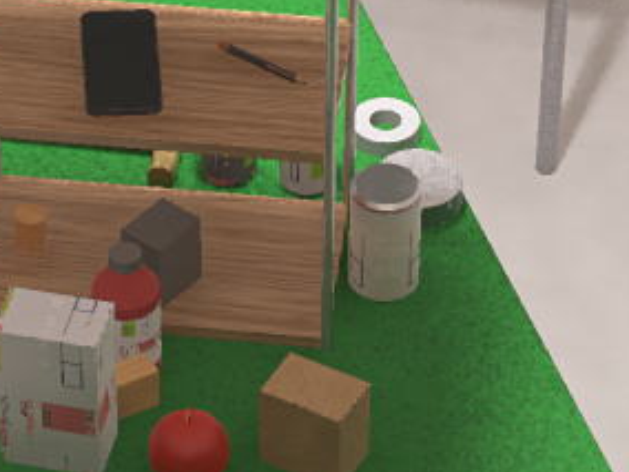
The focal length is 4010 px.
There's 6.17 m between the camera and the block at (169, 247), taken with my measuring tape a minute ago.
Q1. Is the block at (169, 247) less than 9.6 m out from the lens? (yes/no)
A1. Yes.

